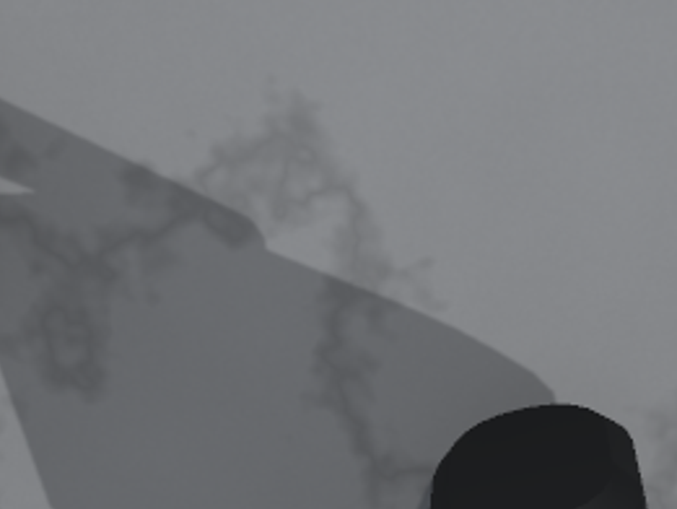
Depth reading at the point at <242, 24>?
about 14.3 cm
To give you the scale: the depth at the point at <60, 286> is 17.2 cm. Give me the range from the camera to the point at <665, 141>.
about 15.6 cm
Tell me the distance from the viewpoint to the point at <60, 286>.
17.2 cm
